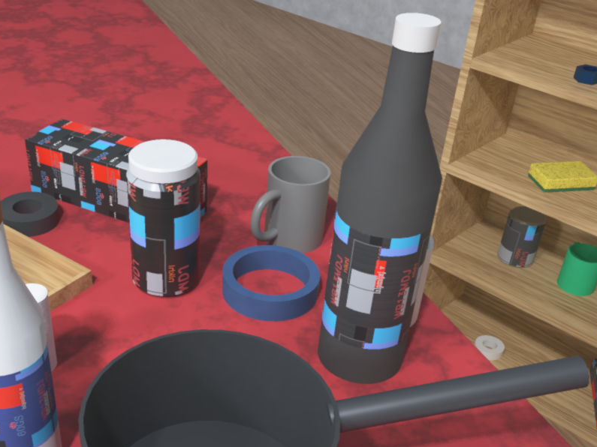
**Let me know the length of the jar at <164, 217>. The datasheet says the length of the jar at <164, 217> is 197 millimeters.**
The stated value is 197 millimeters.

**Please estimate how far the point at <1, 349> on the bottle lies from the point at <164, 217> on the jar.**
I get 330 millimeters.

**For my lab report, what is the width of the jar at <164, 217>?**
85 millimeters wide.

